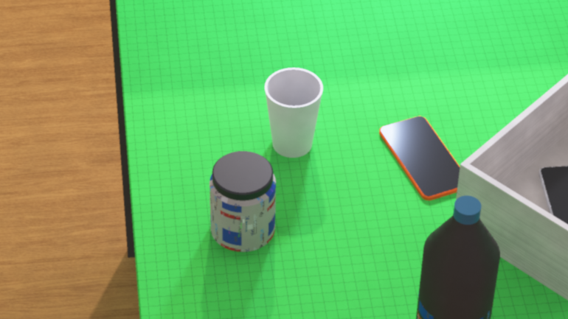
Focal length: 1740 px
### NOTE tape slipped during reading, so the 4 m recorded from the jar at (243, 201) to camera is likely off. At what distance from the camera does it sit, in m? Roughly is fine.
2.3 m, roughly.

